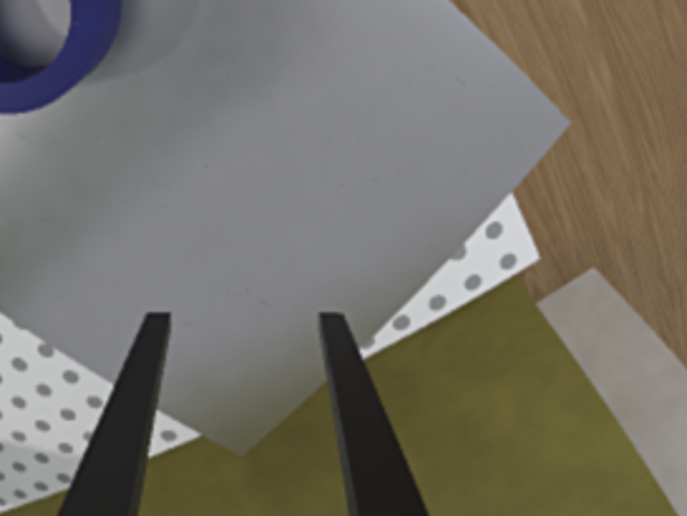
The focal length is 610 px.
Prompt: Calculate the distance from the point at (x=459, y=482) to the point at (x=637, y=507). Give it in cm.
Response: 16.9 cm

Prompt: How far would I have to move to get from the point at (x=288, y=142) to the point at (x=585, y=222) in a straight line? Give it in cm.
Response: 108 cm

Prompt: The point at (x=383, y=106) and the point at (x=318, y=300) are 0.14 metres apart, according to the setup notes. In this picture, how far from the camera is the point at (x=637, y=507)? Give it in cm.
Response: 43 cm

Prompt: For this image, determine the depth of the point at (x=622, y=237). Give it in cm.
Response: 133.5 cm

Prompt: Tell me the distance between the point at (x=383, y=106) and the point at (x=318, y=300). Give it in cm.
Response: 14 cm

